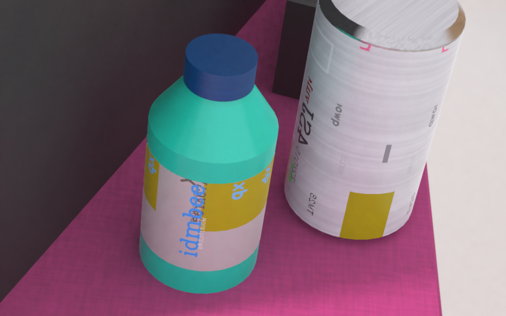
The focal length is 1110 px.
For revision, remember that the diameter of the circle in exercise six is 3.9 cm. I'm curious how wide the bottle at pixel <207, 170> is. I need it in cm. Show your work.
Depth ≈ 48.1 cm
Edge pixels: (145, 154), (271, 172)
Size in pixels = √((271 − 145)² + (172 − 154)²) = 127 px
True size = depth × size in pixels ÷ focal length = 48.1 × 127 ÷ 1110 = 5.5 cm
